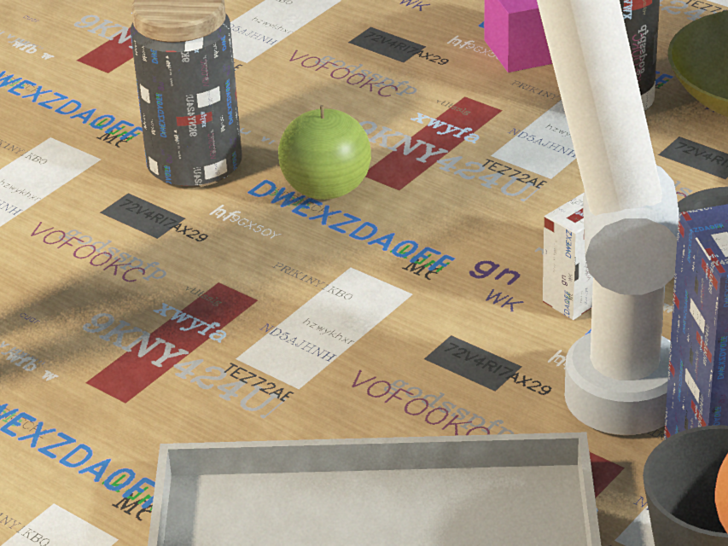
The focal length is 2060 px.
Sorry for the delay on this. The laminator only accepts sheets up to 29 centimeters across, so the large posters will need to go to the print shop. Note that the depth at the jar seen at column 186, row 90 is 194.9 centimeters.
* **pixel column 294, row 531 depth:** 162.6 centimeters
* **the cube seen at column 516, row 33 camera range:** 214.9 centimeters
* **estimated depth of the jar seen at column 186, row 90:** 194.9 centimeters
